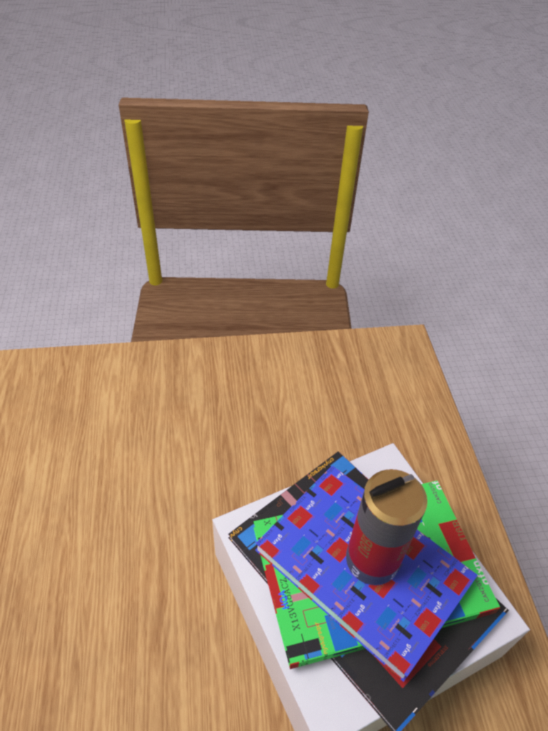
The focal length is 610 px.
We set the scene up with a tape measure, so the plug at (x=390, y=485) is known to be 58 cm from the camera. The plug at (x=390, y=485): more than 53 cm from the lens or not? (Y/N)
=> Y
